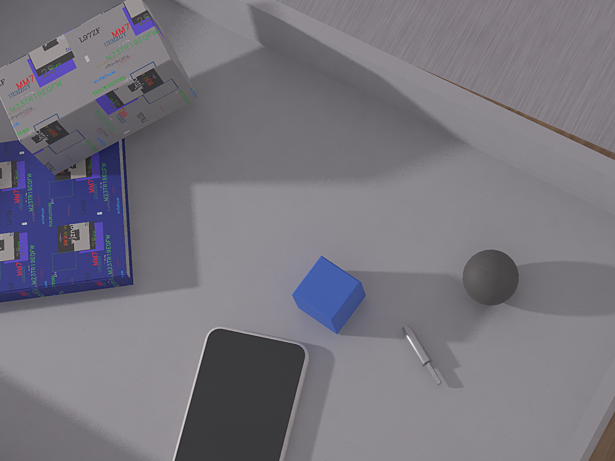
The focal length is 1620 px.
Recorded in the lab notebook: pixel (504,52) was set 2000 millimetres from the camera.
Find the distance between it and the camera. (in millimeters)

2000 millimetres.

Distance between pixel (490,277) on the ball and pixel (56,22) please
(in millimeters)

Around 397 millimetres.

